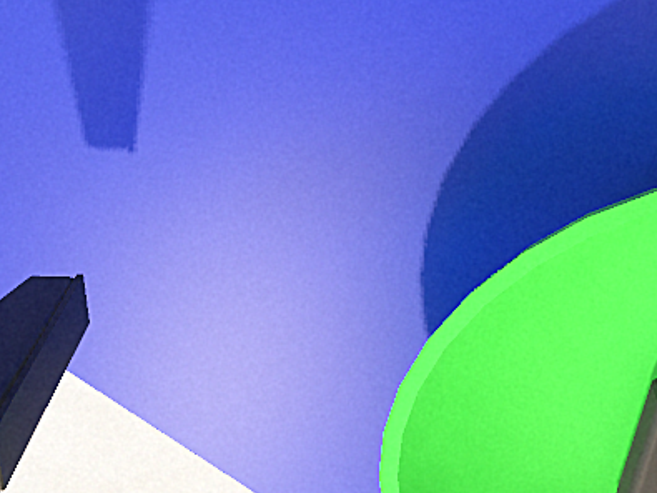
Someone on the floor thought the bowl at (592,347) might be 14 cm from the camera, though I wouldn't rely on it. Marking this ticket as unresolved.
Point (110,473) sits 122 cm from the camera.
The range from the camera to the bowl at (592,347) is 16.3 cm.
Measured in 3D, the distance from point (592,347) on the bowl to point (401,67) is 6.1 cm.
